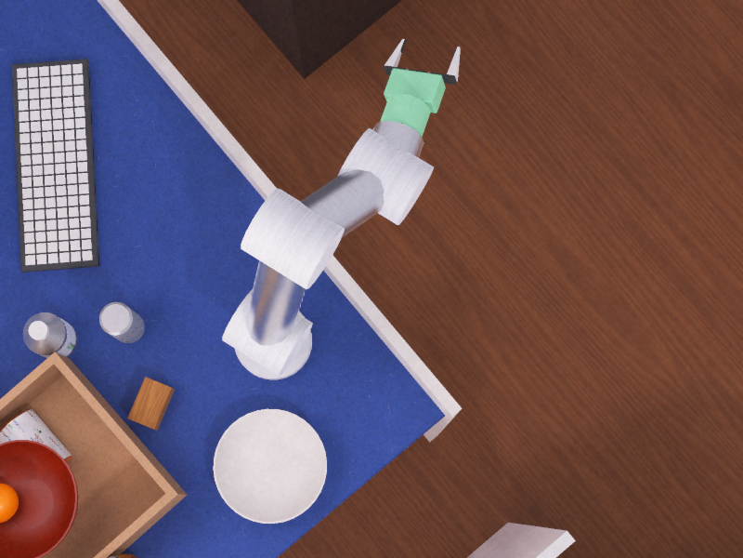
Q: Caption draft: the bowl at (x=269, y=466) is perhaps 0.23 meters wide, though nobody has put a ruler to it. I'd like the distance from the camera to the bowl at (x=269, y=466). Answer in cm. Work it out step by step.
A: Actual size ≈ 18.3 cm
Endpoints: (214, 466), (326, 466)
Apparent size = 326 - 214 = 112 px
Focal length ≈ 1530 px
Depth = focal length × actual size / apparent size = 1530 × 18.3 / 112 = 250.0 cm
